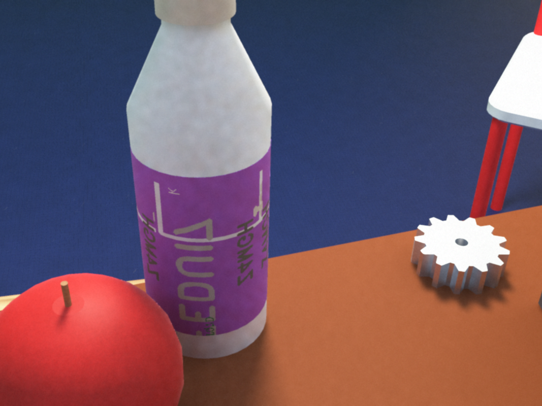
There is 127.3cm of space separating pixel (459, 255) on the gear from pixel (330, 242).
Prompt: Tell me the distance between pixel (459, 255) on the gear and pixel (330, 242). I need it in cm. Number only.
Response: 127.3

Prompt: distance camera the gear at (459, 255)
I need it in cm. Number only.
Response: 36.4

